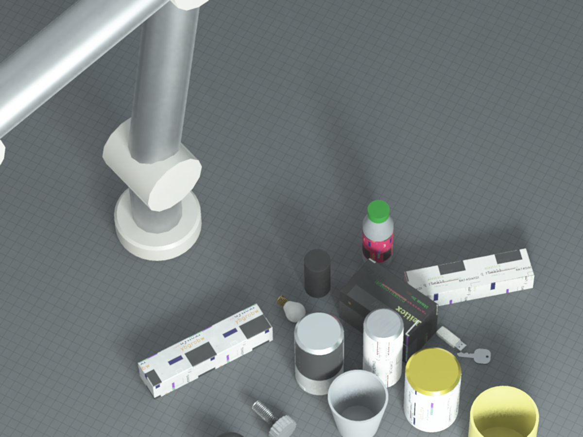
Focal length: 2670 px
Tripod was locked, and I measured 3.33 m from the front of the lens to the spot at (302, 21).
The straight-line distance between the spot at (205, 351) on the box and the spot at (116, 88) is 0.41 m.
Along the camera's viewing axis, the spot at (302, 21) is 3.33 m out.
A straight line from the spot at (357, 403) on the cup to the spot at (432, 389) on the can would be 0.12 m long.
